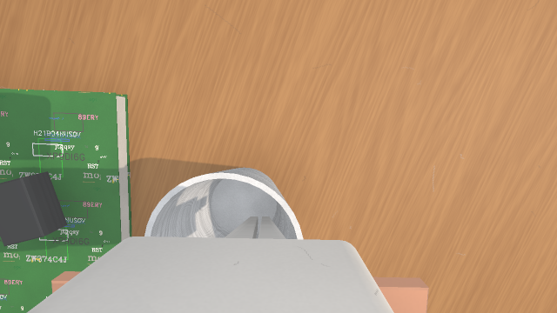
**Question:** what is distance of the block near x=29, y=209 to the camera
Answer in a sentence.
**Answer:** The range from the camera to the block near x=29, y=209 is 19.8 cm.

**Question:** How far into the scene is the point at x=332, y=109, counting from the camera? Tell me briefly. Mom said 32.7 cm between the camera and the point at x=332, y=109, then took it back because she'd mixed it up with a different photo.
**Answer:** The point at x=332, y=109 sits 22.7 cm from the camera.

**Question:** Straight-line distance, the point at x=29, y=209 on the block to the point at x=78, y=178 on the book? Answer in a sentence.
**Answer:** A straight line from the point at x=29, y=209 on the block to the point at x=78, y=178 on the book would be 3.4 cm long.

